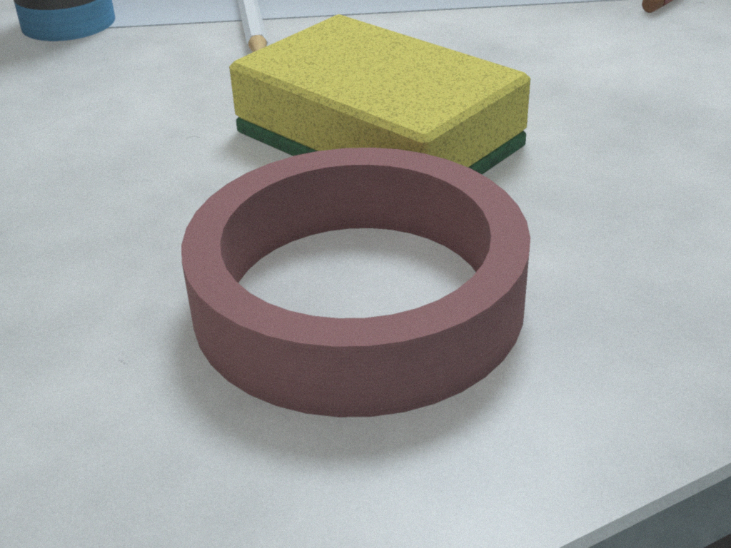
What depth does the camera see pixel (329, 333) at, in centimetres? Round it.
24 centimeters
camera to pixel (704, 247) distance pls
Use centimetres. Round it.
30 centimeters
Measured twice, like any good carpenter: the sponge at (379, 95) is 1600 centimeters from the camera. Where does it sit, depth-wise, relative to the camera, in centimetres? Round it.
I think there's been a mix-up: it looks like 33 centimeters, not 1600 centimeters.
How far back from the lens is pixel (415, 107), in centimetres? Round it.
32 centimeters
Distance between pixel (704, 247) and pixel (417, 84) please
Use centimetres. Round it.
11 centimeters
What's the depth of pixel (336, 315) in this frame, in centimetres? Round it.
28 centimeters
